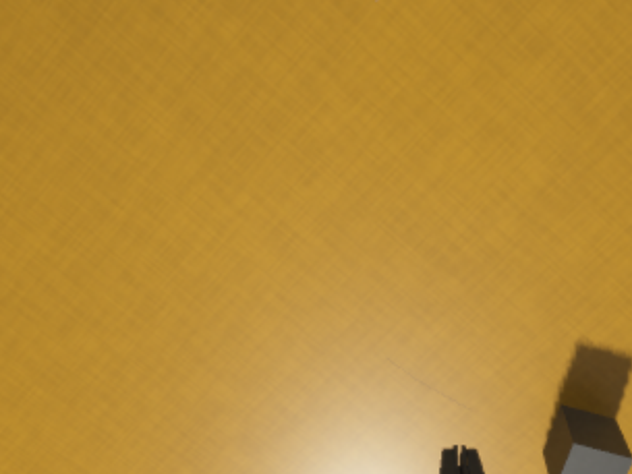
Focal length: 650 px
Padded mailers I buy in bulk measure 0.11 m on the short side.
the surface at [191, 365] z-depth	0.34 m
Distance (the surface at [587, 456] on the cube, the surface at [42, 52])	0.3 m
